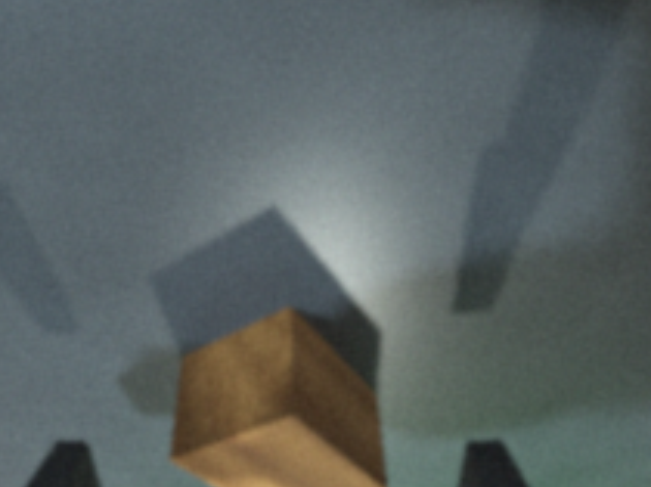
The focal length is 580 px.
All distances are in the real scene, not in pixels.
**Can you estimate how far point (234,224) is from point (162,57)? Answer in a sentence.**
Going straight from point (162,57) to point (234,224) covers 4 cm.

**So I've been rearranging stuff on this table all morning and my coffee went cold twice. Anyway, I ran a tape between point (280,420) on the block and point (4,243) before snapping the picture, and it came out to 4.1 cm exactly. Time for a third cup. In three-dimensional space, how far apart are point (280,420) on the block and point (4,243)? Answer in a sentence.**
The Euclidean distance from point (280,420) on the block to point (4,243) measures 4.1 cm.

